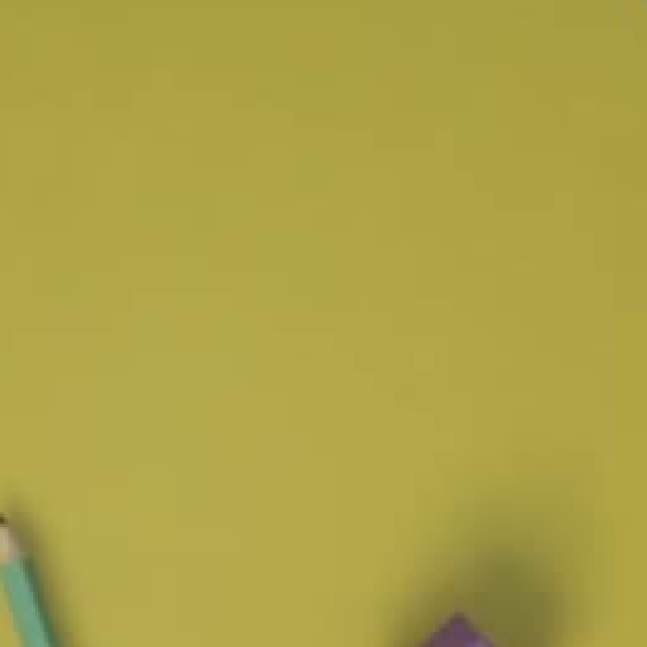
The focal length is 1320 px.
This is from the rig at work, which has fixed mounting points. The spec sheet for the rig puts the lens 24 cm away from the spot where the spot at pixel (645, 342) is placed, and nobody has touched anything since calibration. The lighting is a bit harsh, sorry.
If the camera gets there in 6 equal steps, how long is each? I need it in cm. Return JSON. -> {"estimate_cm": 4}
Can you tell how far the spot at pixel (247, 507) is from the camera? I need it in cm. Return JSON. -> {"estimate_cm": 23.3}
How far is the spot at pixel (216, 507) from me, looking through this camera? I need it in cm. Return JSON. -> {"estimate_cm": 23.3}
